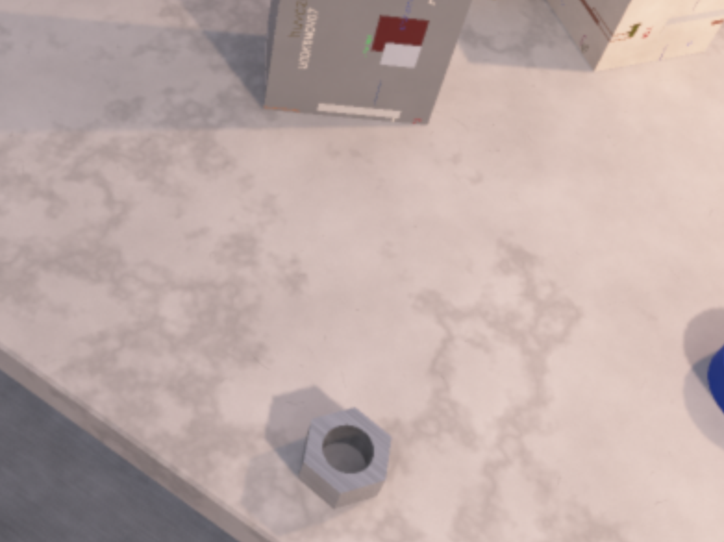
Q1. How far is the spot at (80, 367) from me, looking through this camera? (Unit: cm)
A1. 49.1 centimeters

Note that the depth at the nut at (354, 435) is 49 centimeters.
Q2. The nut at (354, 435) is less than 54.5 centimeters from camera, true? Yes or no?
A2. yes

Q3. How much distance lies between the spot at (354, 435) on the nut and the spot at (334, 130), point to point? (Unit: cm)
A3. 20.4 centimeters

